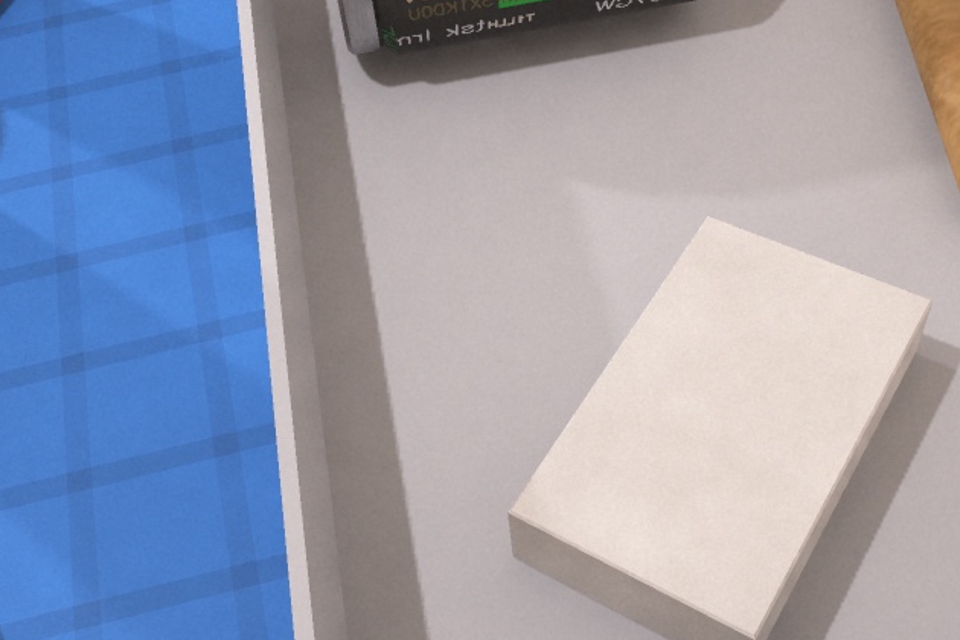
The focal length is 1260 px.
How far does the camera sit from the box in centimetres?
The depth of the box is 37 cm.
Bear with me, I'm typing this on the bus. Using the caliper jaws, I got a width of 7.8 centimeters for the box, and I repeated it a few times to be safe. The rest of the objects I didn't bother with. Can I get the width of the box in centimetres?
The true width of the box is 7.8 cm.
